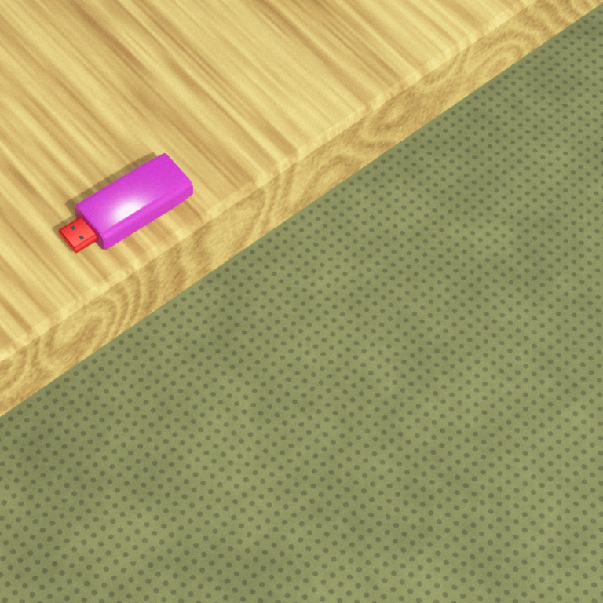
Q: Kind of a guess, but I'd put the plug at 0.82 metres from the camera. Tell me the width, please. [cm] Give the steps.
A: Depth ≈ 45.2 cm
Edges: (110, 184), (138, 229)
Apparent size = √((138 − 110)² + (229 − 184)²) = 53 px
Focal length ≈ 1760 px
Real size = depth × apparent size / focal length = 45.2 × 53 / 1760 = 1.4 cm
